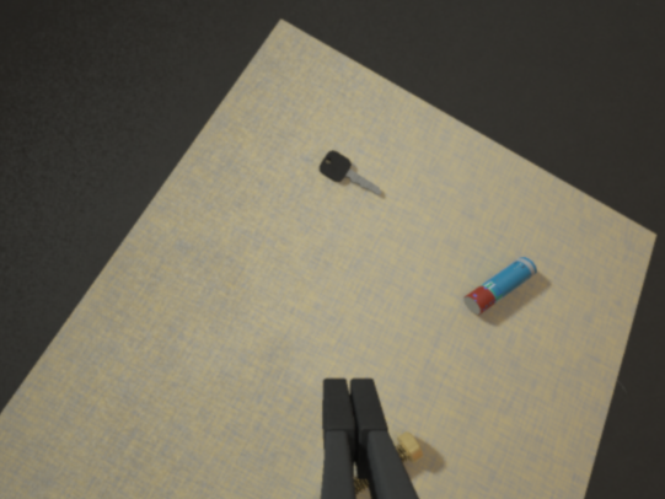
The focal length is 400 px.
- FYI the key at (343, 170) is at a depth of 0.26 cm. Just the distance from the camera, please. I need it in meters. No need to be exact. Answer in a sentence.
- Roughly 0.26 metres. The 0.26 cm figure must have the wrong number or unit.
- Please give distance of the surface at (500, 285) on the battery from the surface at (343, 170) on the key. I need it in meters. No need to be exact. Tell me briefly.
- Somewhere around 0.12 metres.
